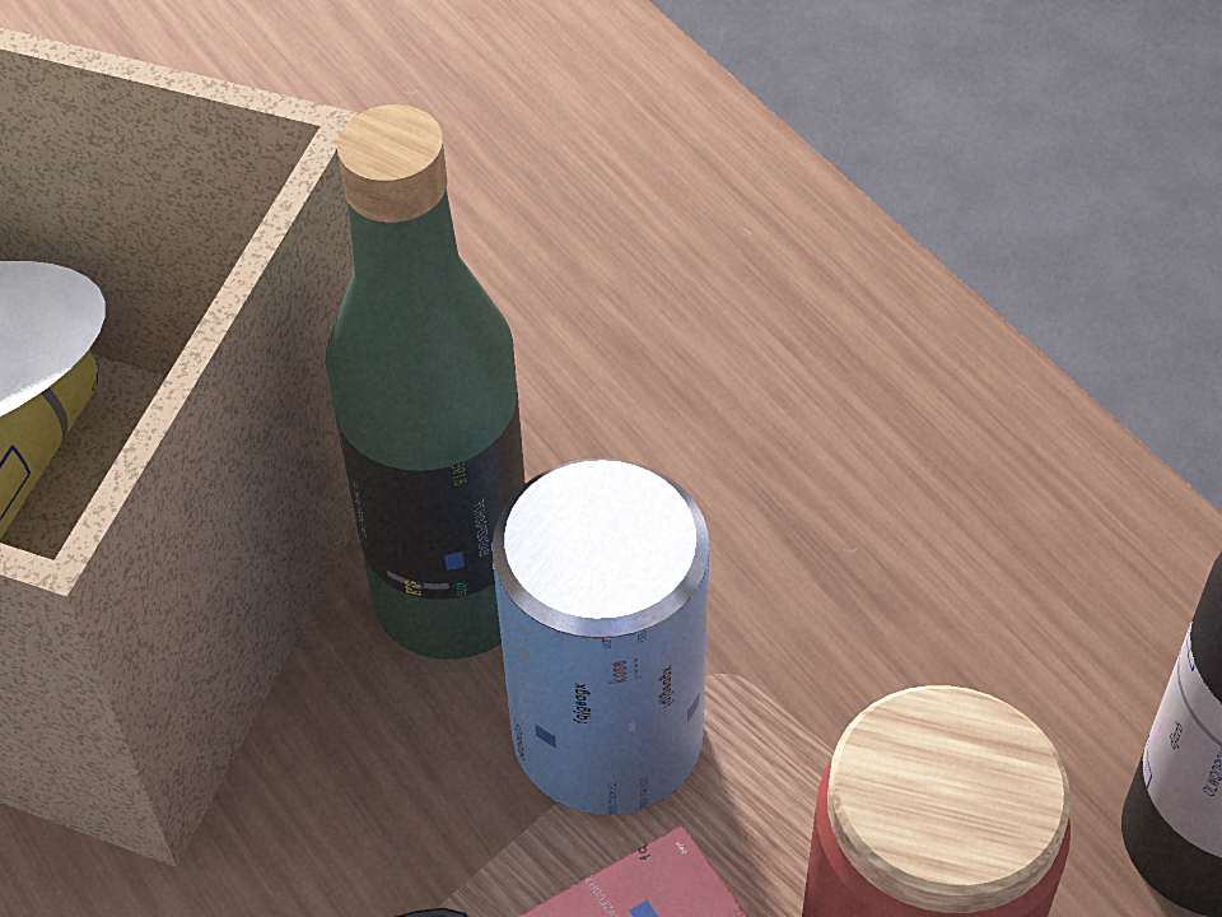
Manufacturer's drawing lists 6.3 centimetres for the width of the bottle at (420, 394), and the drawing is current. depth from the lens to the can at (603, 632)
Approx. 68.8 centimetres
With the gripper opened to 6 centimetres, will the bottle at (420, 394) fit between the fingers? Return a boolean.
False
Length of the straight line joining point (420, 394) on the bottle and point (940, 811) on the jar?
Approx. 21.6 centimetres
